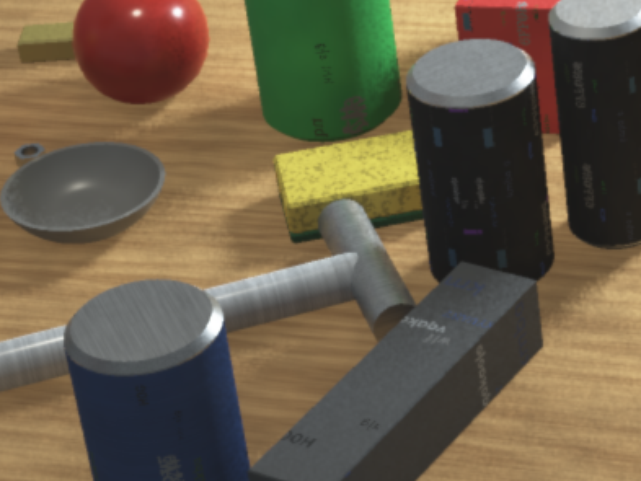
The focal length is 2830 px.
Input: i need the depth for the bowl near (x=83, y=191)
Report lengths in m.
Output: 1.6
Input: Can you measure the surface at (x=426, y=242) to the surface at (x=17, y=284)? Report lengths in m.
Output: 0.2
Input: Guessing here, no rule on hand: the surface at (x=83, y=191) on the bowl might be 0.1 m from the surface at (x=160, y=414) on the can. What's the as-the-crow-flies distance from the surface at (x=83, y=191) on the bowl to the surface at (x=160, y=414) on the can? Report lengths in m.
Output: 0.3
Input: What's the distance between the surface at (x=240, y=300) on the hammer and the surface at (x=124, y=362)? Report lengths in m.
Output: 0.2
